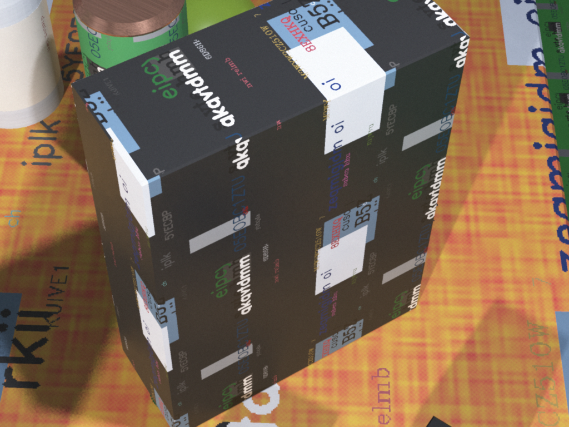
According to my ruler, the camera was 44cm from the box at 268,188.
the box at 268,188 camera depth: 44cm
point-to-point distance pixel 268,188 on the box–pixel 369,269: 11cm
